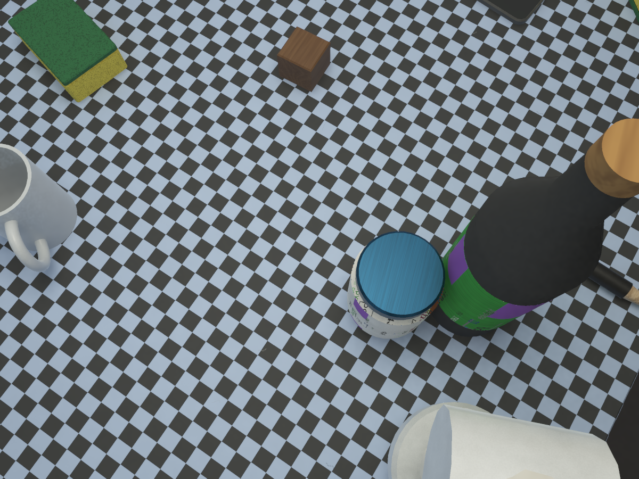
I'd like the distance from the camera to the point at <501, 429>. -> Depth: 0.317 meters.
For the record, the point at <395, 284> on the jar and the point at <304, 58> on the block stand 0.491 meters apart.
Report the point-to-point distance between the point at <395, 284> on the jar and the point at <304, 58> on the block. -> I get 0.491 meters.
